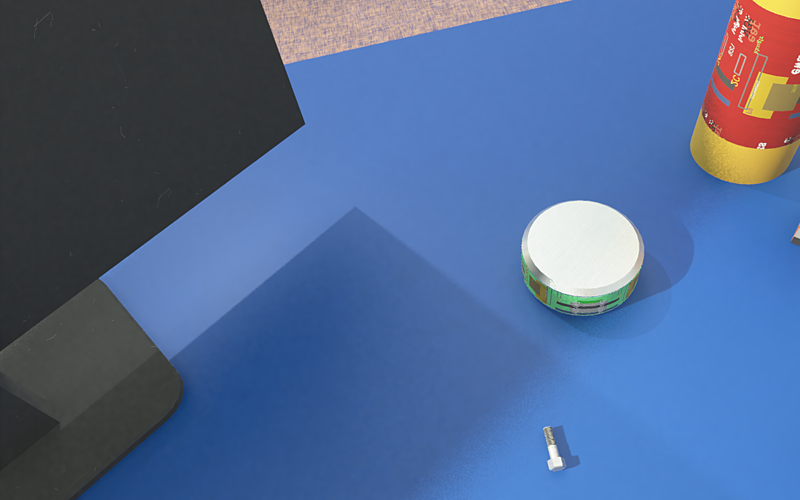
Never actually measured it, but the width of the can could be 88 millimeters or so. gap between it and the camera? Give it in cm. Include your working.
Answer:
Physical size ~ 8.2 cm
Opposite edges: (522, 246), (640, 269)
Apparent size = sqrt((640 - 522)**2 + (269 - 246)**2) = 120 px
Focal length ~ 620 px
Distance = focal length * physical size / apparent size = 620 * 8.2 / 120 = 42.4 cm
